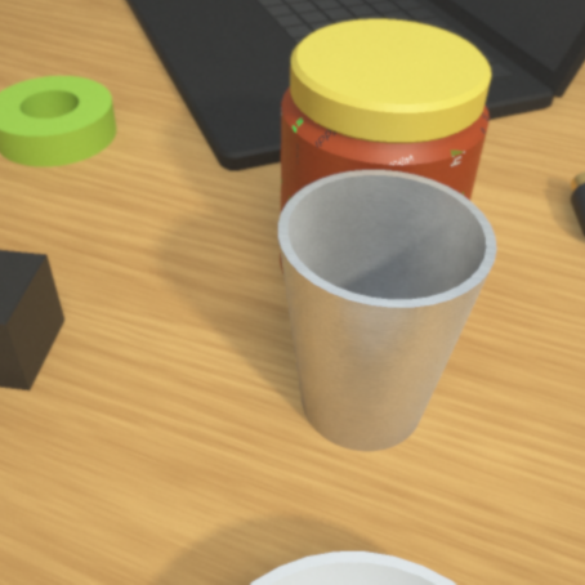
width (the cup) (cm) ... 5.8
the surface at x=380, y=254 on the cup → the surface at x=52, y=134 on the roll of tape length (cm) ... 20.5
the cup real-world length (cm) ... 9.3
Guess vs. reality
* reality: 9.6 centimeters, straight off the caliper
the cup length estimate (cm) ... 9.6
